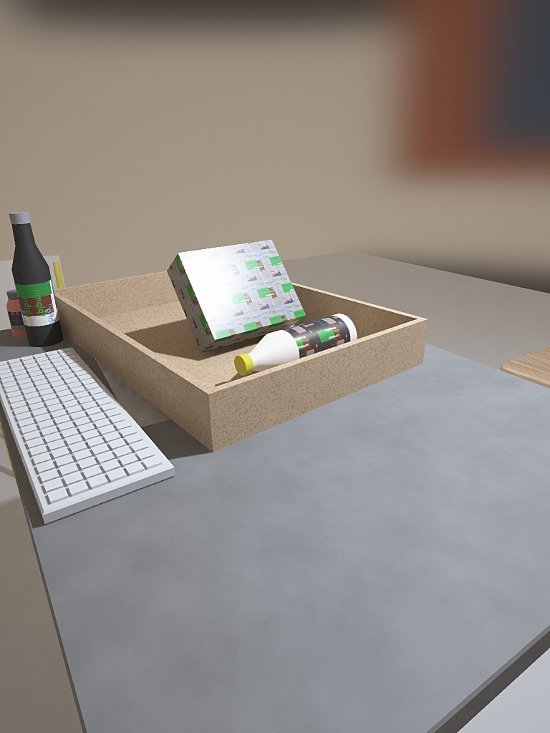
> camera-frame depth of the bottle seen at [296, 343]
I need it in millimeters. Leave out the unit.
724
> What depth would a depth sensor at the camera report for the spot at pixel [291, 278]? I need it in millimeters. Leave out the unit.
5425
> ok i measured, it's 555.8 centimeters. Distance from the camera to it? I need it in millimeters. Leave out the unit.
5558
